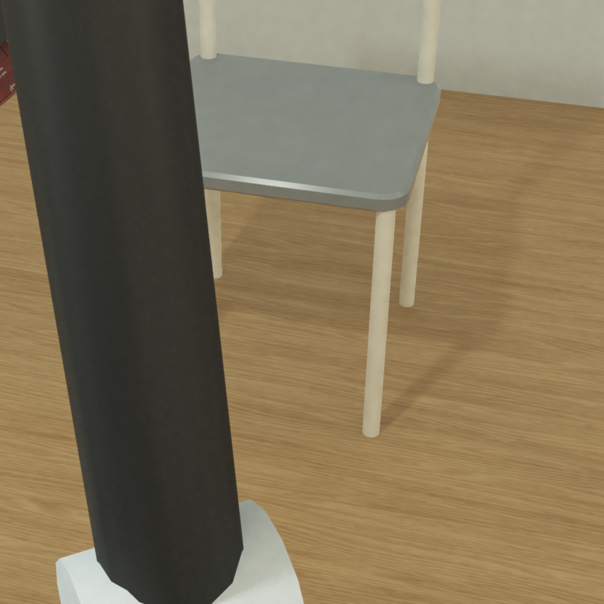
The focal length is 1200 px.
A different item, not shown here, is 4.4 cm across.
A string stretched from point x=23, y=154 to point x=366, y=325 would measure 98.9 cm.
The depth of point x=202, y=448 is 56.2 cm.
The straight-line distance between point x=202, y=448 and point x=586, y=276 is 191.6 cm.
